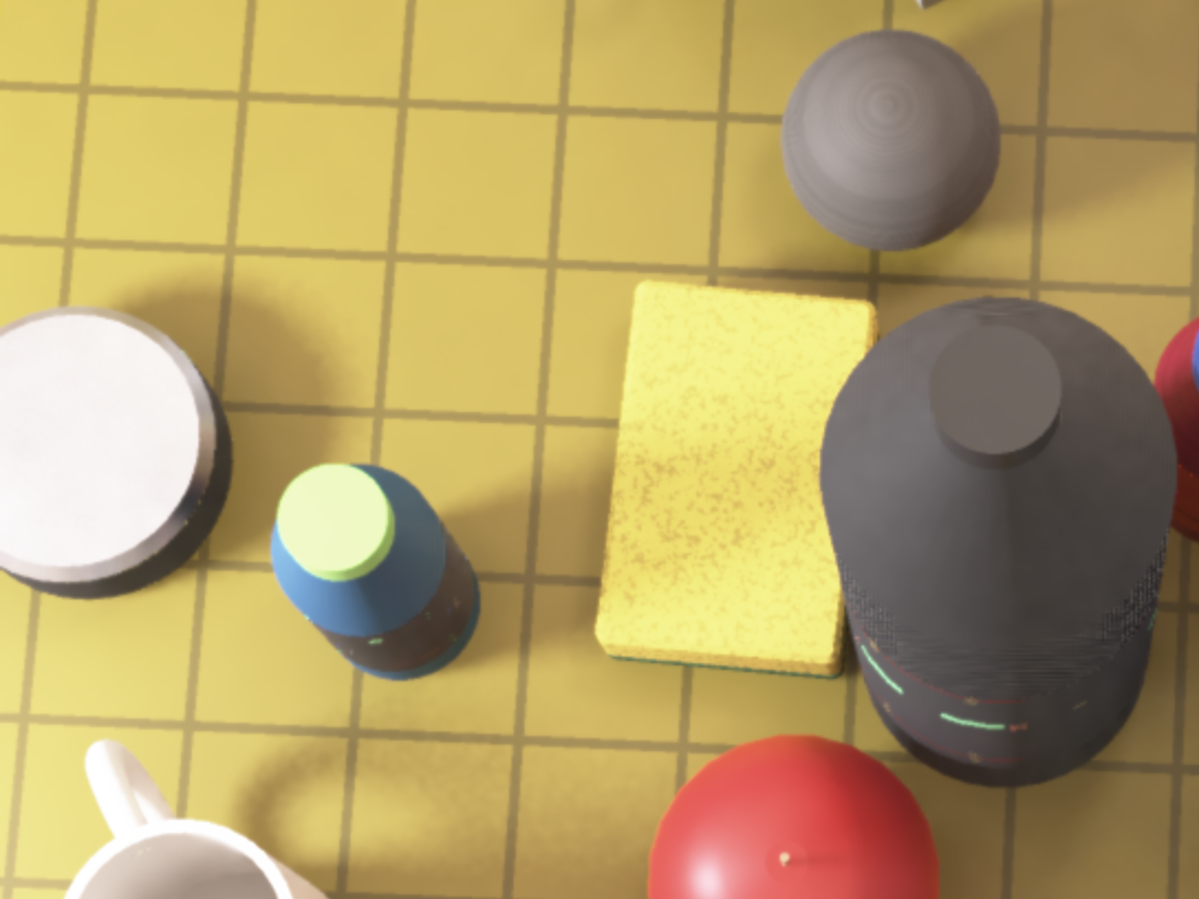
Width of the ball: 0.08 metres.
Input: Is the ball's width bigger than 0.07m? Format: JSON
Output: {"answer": true}
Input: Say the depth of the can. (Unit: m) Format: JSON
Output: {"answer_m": 1.426}
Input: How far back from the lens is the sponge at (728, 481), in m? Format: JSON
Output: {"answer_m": 1.433}
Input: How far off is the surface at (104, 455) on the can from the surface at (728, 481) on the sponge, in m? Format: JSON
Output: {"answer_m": 0.229}
